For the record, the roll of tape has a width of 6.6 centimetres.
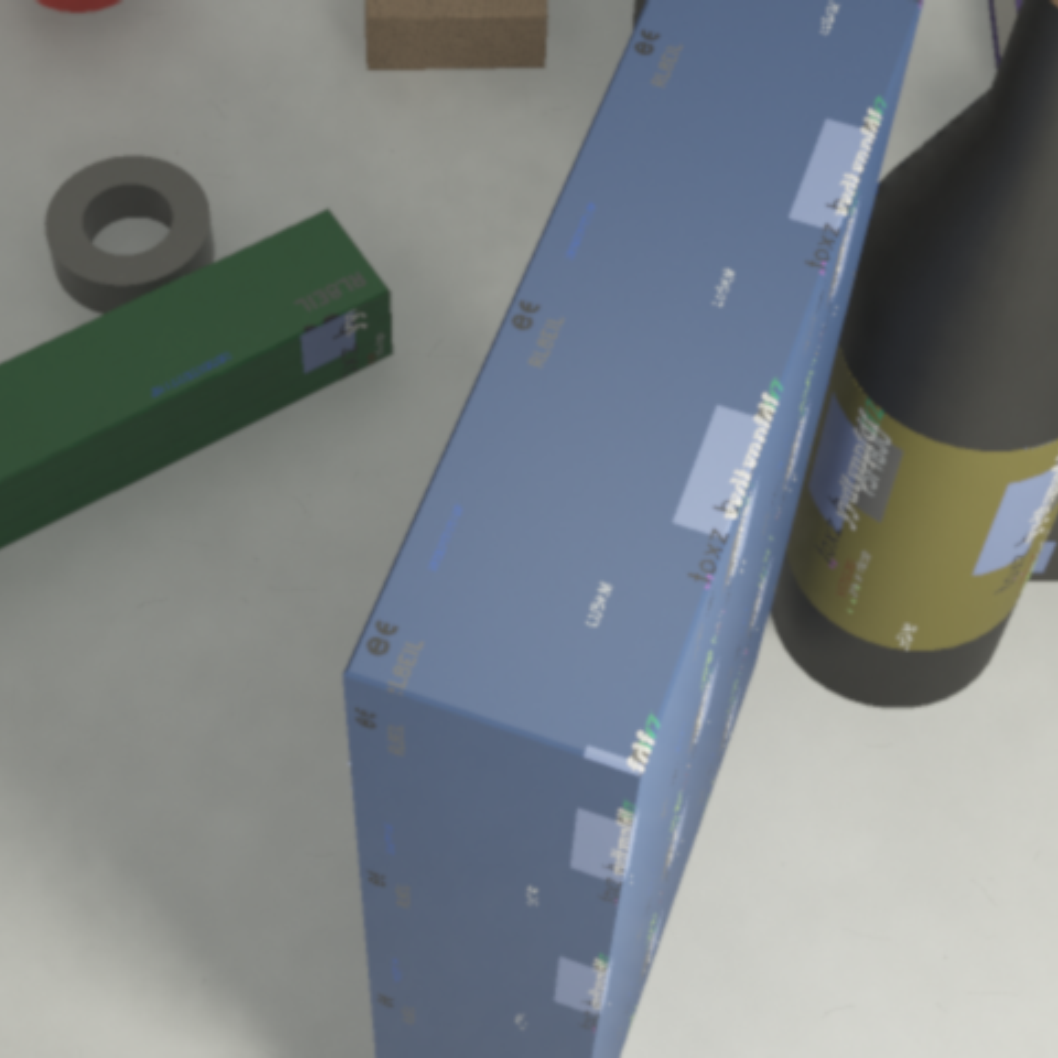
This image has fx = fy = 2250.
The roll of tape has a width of 6.6 centimetres.
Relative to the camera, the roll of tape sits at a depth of 91.6 centimetres.
